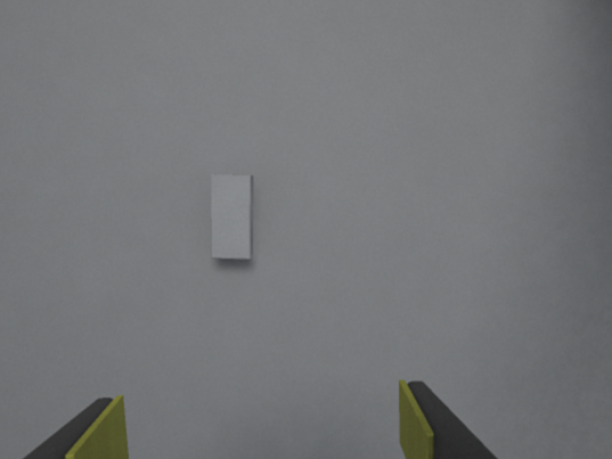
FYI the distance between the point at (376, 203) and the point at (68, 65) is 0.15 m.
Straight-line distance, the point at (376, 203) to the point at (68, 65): 0.15 m.
